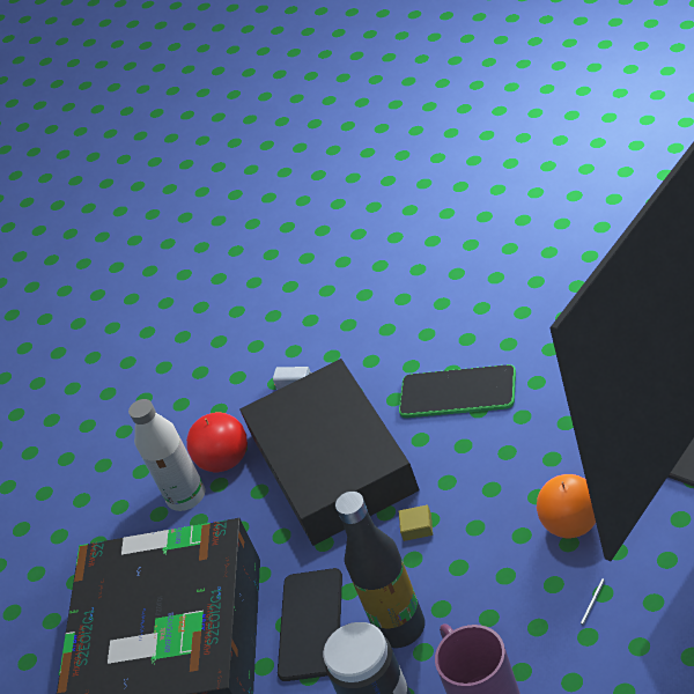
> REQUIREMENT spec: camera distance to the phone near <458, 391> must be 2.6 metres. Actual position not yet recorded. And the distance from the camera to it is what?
2.08 metres
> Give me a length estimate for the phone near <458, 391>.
0.15 metres
